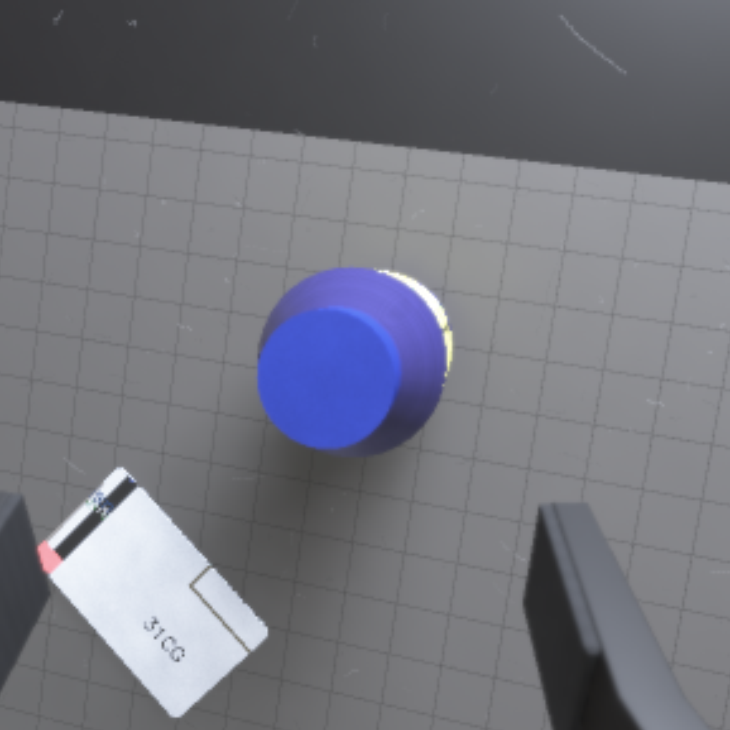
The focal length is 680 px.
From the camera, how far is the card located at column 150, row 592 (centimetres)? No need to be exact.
27
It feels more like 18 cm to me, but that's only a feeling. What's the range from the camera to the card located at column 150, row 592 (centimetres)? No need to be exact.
27
